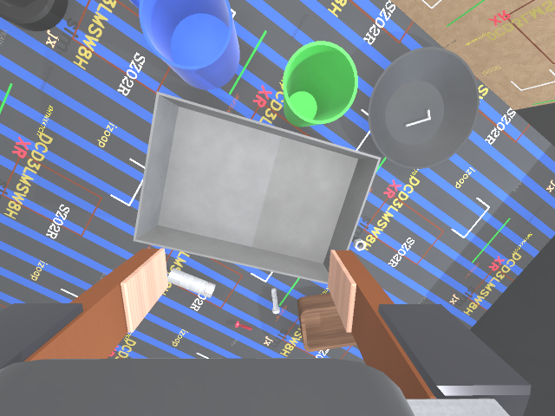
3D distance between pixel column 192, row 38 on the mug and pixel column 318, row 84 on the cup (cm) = 17
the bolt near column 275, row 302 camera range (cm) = 37.7
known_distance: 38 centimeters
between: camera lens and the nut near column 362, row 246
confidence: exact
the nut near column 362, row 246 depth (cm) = 38
